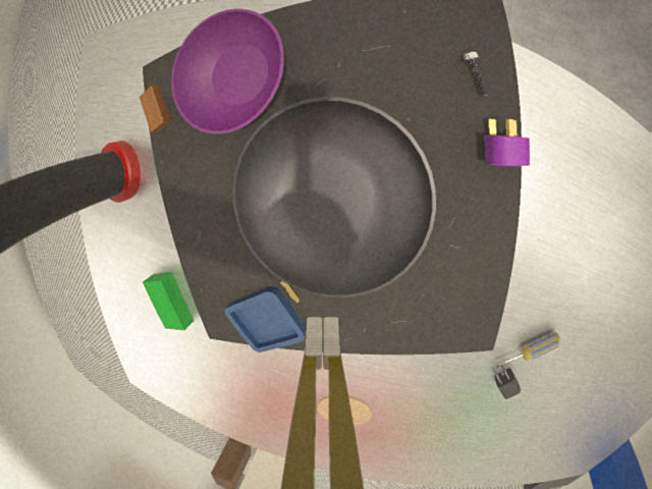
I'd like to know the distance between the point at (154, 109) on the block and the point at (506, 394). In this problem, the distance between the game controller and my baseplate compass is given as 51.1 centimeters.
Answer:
59.9 centimeters
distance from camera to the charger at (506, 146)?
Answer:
18.7 centimeters
